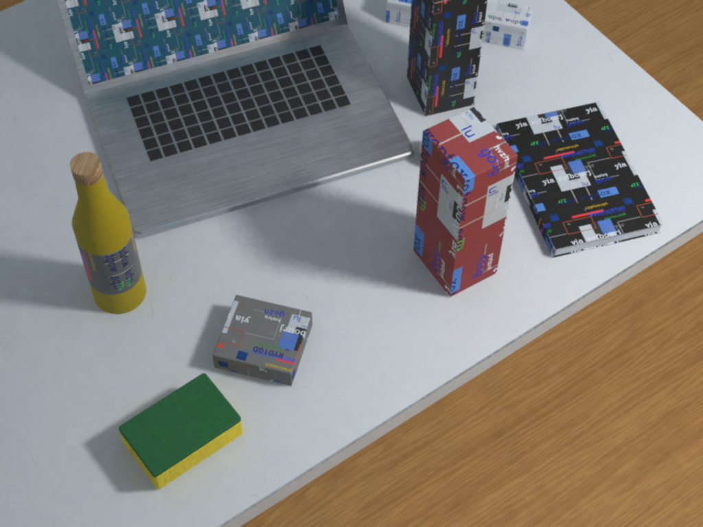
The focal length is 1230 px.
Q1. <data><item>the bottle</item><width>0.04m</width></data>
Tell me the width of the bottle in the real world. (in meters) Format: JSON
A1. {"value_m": 0.04}

